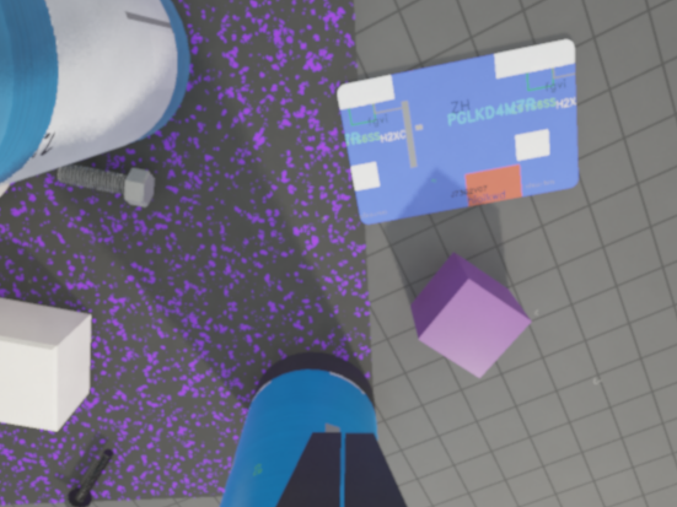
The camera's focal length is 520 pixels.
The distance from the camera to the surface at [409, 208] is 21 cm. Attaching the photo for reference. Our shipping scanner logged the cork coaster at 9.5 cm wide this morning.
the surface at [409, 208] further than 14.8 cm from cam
yes

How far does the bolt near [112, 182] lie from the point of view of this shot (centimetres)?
20.1 cm

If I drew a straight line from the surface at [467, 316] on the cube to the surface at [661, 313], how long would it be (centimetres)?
9.8 cm

